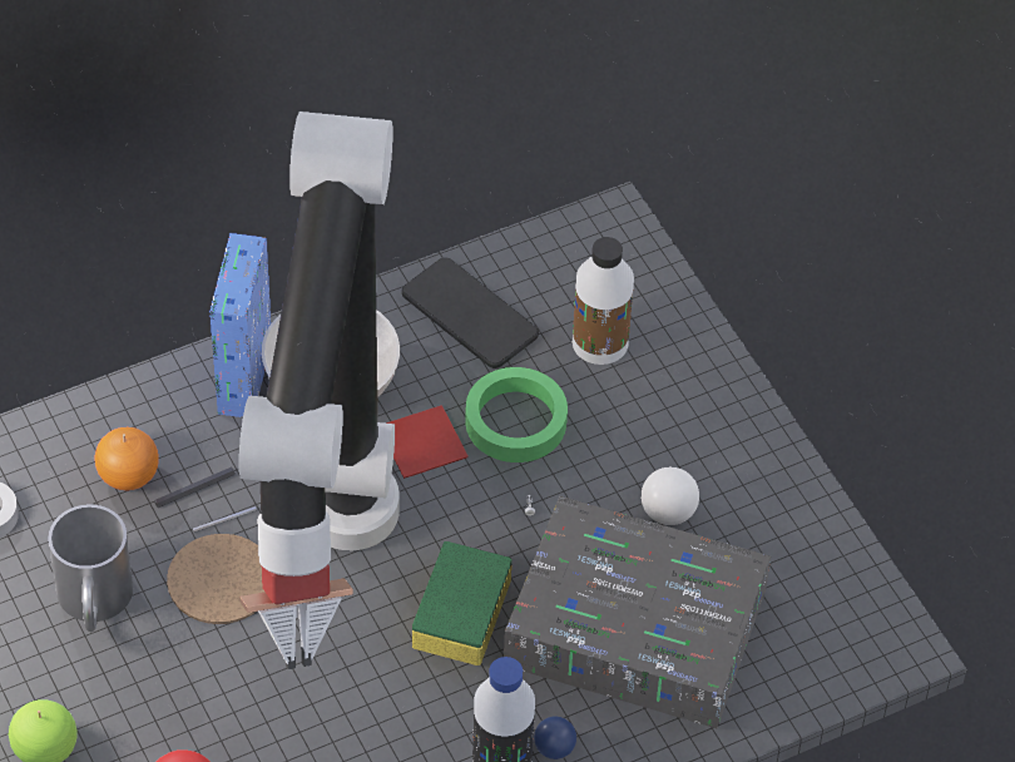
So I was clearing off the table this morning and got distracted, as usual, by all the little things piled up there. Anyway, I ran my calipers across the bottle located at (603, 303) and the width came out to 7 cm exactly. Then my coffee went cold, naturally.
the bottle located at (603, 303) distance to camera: 414 cm
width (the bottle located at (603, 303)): 7 cm
